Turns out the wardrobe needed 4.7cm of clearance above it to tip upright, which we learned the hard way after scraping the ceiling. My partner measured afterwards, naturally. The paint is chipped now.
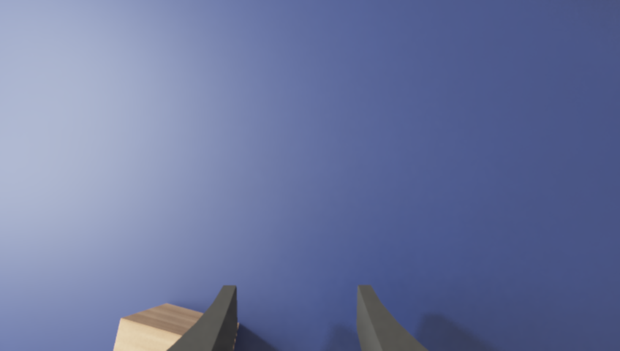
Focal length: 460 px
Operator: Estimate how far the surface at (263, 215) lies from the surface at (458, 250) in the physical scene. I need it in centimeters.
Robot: 8
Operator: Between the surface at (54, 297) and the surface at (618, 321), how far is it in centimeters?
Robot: 22
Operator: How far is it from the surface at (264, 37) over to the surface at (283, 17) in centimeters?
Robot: 1
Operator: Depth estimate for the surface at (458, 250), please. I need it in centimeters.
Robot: 17
